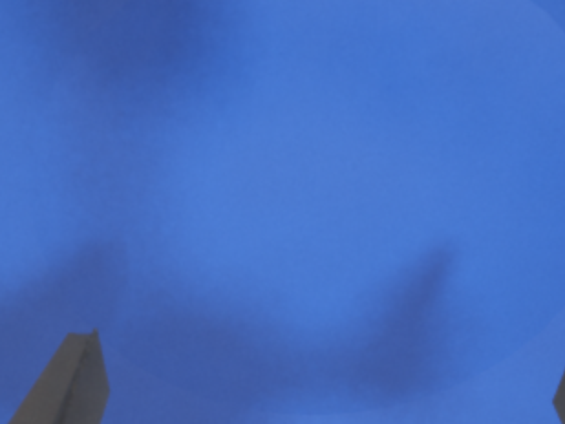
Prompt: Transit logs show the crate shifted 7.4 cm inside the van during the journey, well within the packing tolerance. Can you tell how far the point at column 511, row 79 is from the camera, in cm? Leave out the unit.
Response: 12.7

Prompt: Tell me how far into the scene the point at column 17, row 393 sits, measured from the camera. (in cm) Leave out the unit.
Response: 17.5

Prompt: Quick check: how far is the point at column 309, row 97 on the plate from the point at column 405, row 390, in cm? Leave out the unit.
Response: 10.3

